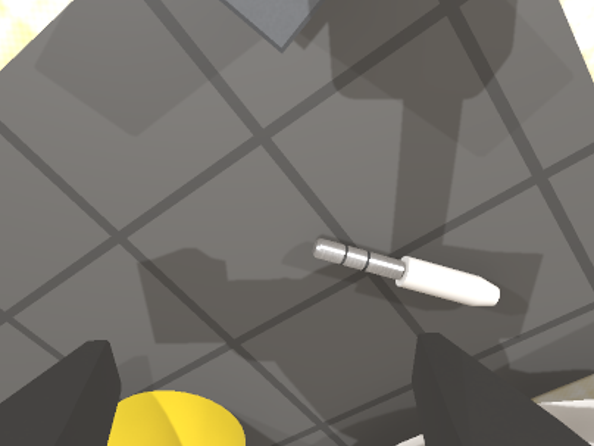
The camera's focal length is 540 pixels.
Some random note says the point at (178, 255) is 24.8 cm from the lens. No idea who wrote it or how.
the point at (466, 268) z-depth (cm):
18.2
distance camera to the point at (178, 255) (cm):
17.8
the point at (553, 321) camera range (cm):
19.5
